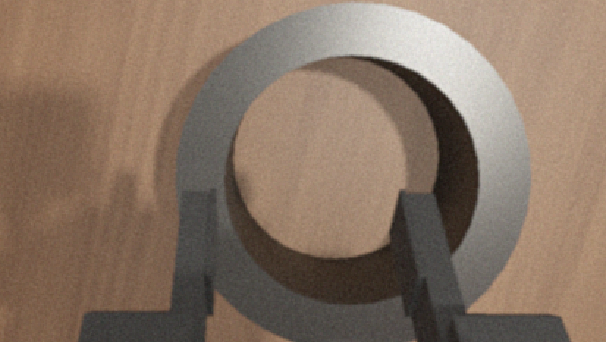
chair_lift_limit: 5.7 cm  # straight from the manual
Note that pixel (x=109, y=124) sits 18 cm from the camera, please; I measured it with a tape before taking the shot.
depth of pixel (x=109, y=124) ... 18 cm
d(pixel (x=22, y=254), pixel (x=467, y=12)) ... 14.8 cm
